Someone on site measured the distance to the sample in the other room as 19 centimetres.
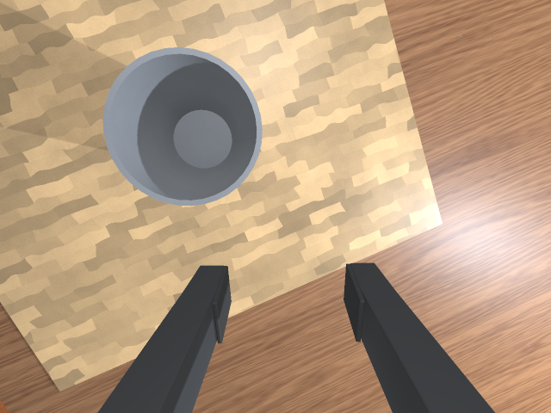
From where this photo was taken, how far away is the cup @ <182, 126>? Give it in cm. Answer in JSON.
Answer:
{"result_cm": 25.1}
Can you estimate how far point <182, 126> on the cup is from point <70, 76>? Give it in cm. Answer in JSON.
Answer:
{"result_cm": 9.3}
